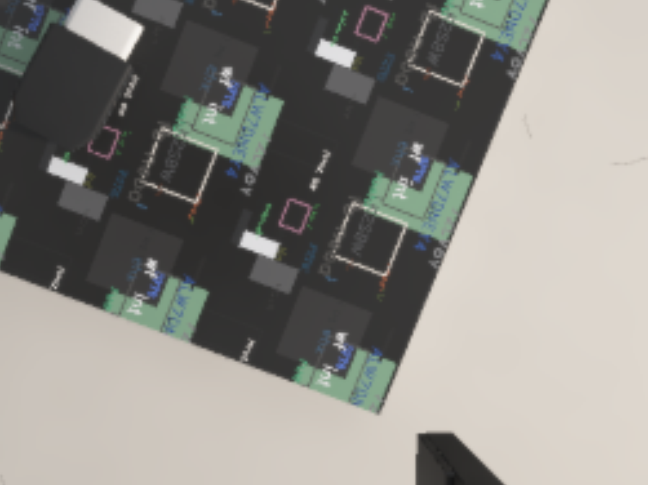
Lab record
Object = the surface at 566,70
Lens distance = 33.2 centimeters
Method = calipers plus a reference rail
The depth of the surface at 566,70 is 33.2 centimeters.
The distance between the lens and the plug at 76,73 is 27.3 centimeters.
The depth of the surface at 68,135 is 27.7 centimeters.
